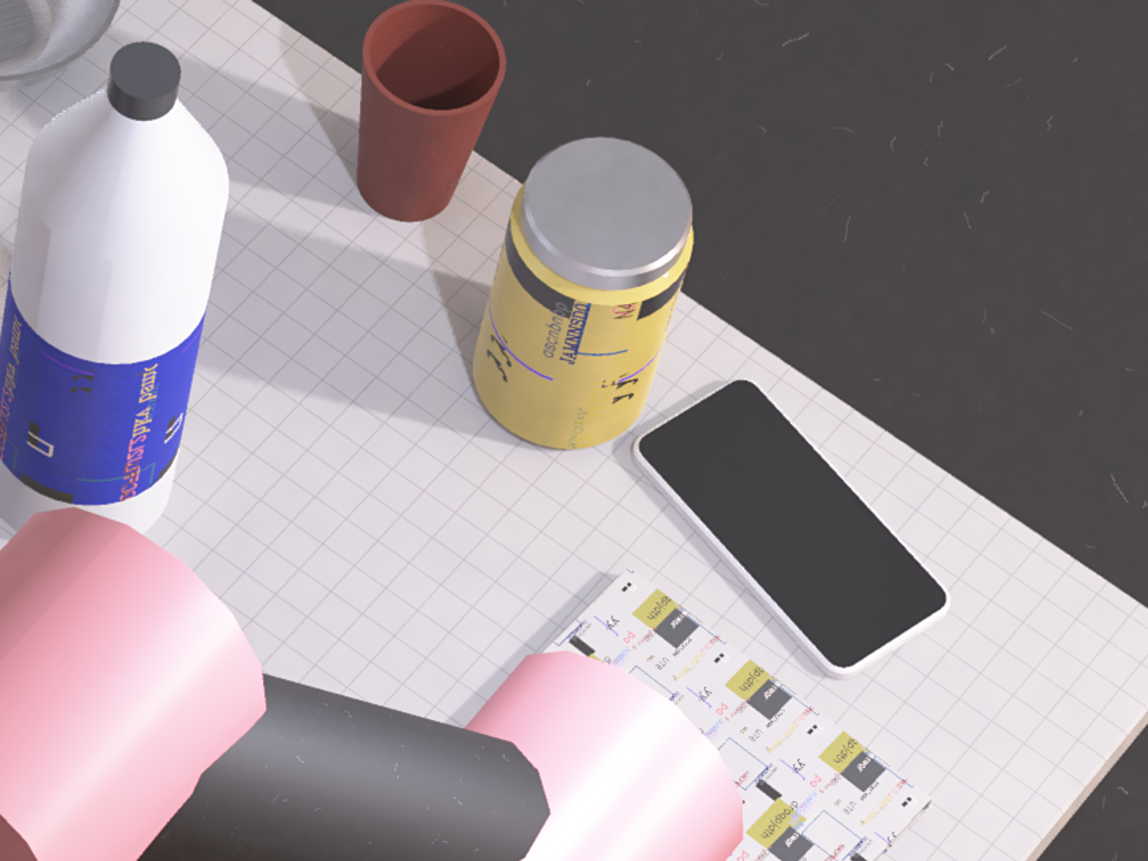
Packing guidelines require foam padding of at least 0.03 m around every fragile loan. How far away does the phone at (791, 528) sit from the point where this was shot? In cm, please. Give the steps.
Actual span ≈ 15.5 cm
Edges: (684, 408), (898, 646)
Span in pixels = √((898 − 684)² + (646 − 408)²) = 320 px
Focal length ≈ 6430 px
Depth = focal length × actual span / span in pixels = 6430 × 15.5 / 320 = 311.5 cm
